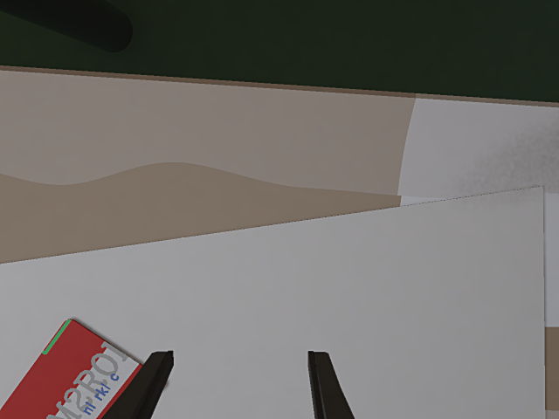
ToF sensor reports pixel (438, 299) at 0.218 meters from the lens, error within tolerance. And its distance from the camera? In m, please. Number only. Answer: 0.218
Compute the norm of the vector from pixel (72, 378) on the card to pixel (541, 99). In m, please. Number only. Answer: 1.216
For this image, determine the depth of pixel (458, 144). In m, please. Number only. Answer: 0.201
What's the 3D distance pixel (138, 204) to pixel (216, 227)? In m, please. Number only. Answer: 0.04
